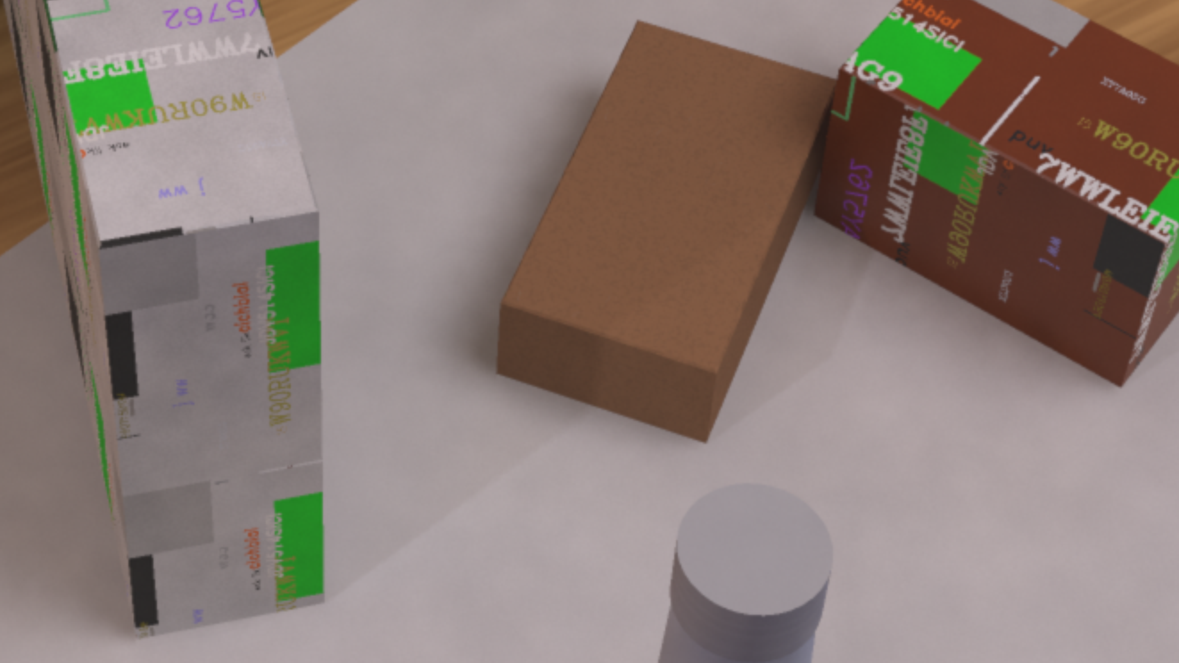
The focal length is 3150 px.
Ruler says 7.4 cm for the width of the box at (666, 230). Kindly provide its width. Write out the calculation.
Physical size = 7.4 cm, as given
There's nothing to calculate: the width is 7.4 cm.
